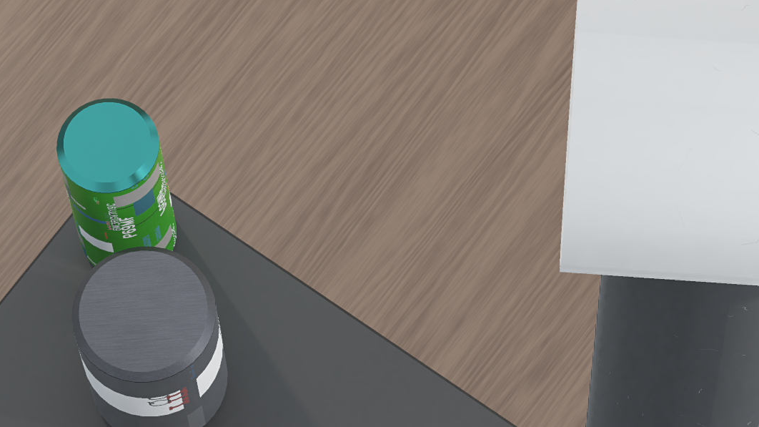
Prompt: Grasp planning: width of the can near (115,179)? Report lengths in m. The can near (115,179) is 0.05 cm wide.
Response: That 0.05 cm doesn't fit this picture. I'd estimate 0.05 m.

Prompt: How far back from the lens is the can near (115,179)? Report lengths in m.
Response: Maybe 1.73 m.

